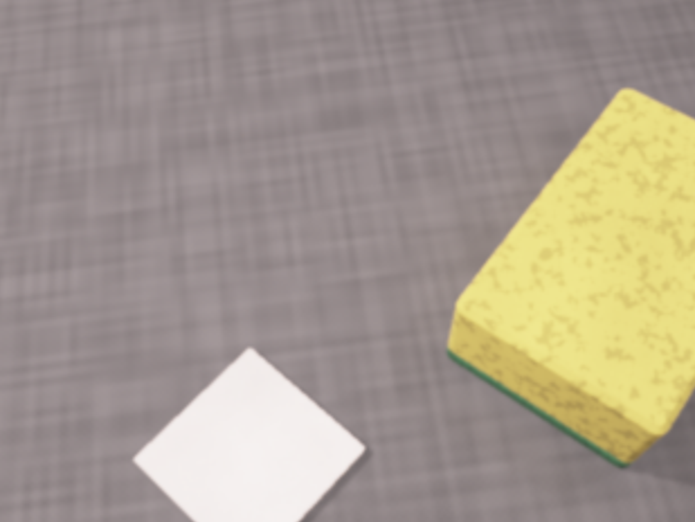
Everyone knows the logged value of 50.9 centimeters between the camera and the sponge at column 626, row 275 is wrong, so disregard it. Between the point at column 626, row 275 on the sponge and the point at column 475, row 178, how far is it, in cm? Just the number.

8.3

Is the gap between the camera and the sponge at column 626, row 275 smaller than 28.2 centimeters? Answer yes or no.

yes

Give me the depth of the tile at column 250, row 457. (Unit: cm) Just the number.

24.6

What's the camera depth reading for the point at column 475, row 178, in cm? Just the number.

30.3

